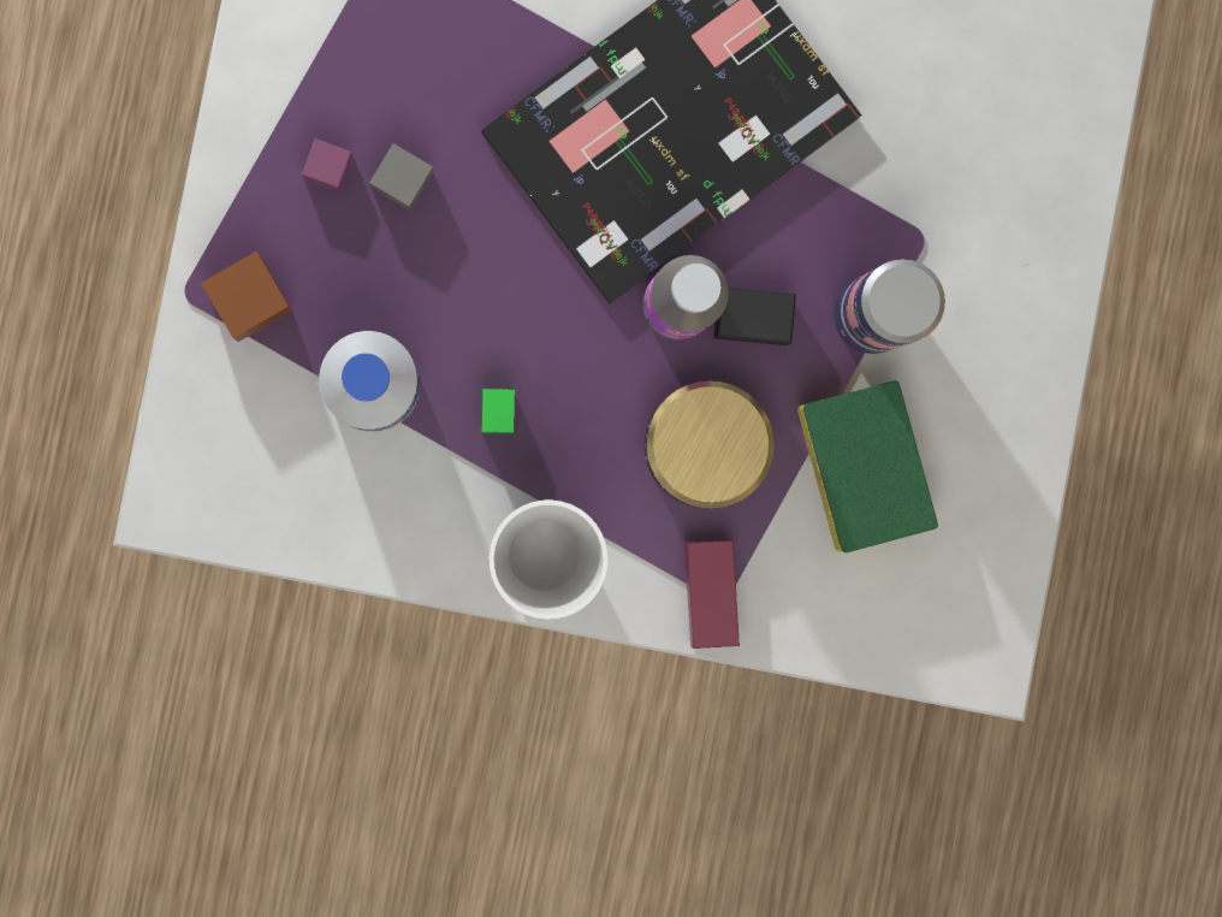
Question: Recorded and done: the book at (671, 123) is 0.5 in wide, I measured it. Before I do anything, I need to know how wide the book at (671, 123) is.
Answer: I think there's been a mix-up: it looks like 0.5 feet, not 0.5 in.

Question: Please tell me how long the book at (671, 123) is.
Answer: around 0.7 feet

